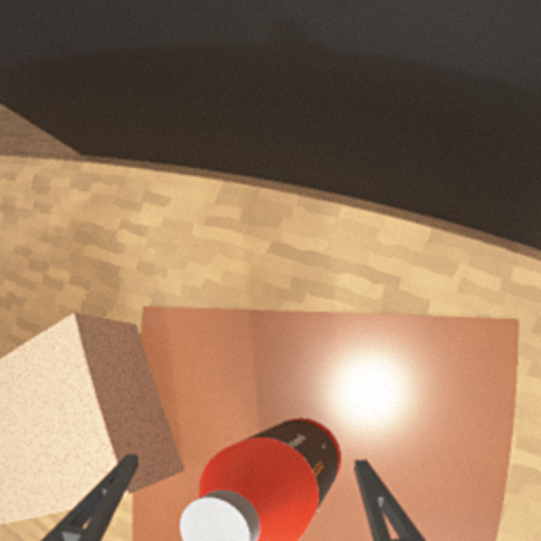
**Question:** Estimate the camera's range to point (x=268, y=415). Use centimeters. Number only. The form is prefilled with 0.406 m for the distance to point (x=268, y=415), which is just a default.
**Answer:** 30

